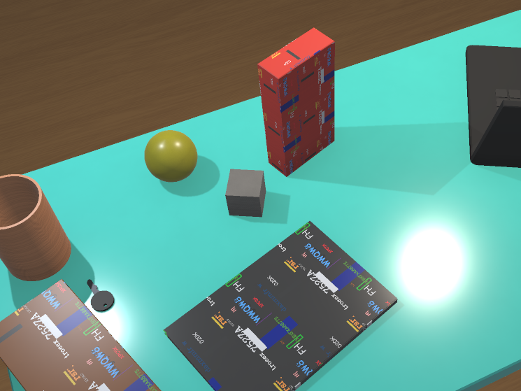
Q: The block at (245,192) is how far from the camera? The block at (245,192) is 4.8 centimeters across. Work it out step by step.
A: Real size = 4.8 cm (your figure)
Edge pixels: (226, 192), (265, 193)
Size in pixels = √((265 − 226)² + (193 − 192)²) = 39 px
Focal length ≈ 700 px
Distance from the camera = focal length × real size ÷ size in pixels = 700 × 4.8 ÷ 39 = 86.2 cm
